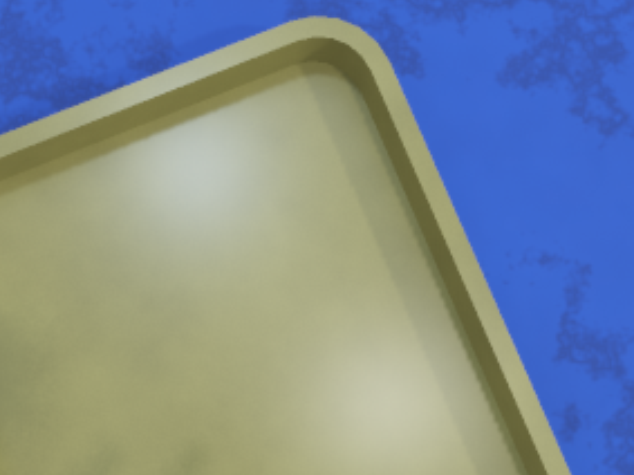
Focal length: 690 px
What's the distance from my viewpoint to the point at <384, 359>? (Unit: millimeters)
250 mm
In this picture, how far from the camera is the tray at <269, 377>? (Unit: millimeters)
243 mm
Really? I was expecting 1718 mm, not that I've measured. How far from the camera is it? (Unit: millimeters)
243 mm
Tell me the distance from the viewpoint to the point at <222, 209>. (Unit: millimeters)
255 mm
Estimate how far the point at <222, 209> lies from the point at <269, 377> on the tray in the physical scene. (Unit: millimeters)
64 mm
